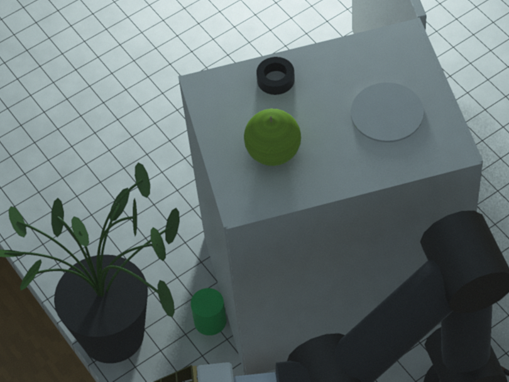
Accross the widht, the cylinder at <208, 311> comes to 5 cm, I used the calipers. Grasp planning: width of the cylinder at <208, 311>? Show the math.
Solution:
Real size ≈ 5.0 cm (as stated)
No estimate is needed, so the answer is 5.0 cm.
